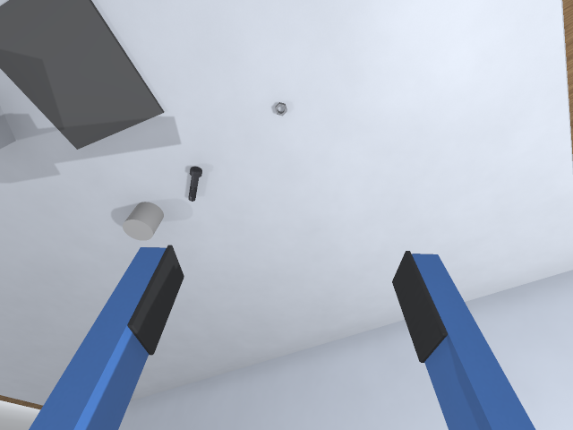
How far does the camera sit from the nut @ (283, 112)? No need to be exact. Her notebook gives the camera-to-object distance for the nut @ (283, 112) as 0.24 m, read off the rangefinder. 0.24 m
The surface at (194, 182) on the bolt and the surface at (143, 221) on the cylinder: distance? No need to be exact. 0.07 m
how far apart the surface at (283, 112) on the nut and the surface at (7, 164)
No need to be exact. 0.31 m
